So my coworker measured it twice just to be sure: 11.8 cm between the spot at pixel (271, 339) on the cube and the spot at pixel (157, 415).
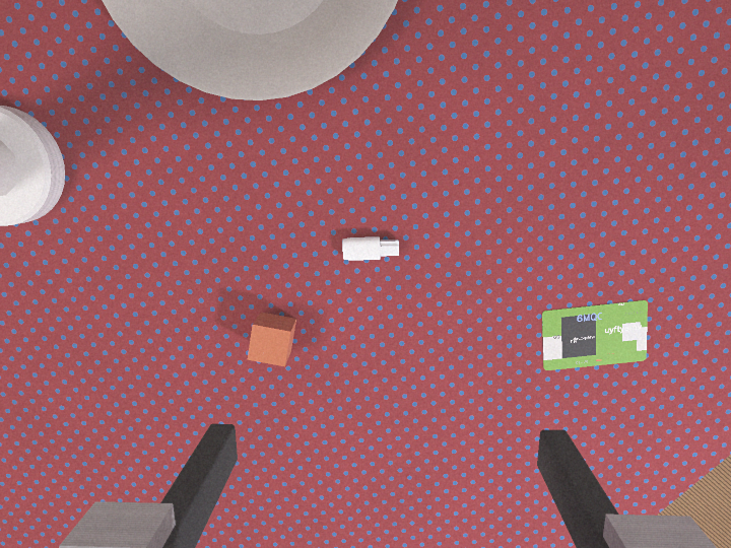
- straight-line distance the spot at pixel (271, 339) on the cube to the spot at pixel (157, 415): 11.8 cm
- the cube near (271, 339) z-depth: 31.1 cm
